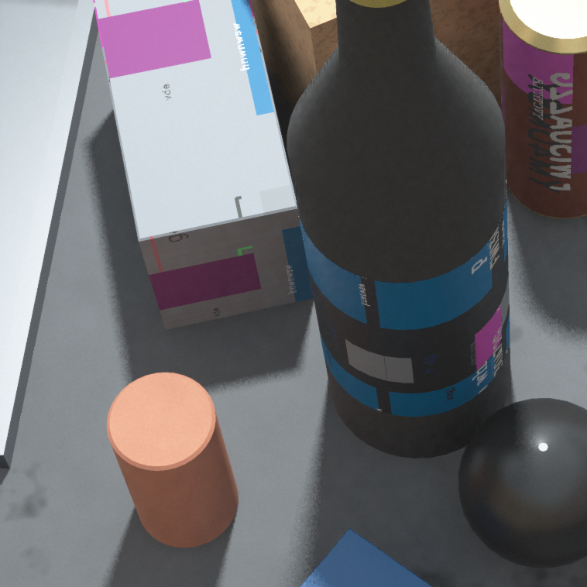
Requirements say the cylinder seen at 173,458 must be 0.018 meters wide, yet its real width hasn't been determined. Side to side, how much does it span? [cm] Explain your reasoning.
Distance from the camera ≈ 88.3 cm
Edges: (125, 479), (223, 441)
Apparent size = √((223 − 125)² + (479 − 441)²) = 105 px
Focal length ≈ 2320 px
True size = distance from the camera × apparent size ÷ focal length = 88.3 × 105 ÷ 2320 = 4.0 cm
